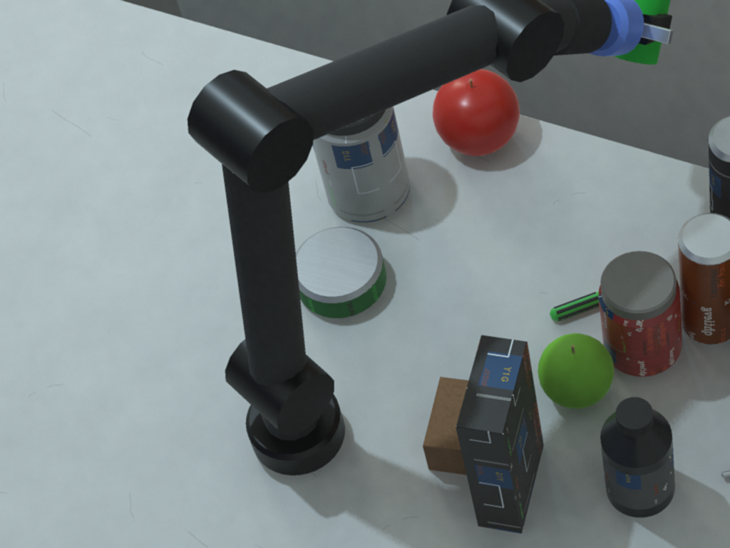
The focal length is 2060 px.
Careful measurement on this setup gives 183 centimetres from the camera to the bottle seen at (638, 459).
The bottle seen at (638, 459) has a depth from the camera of 183 centimetres.
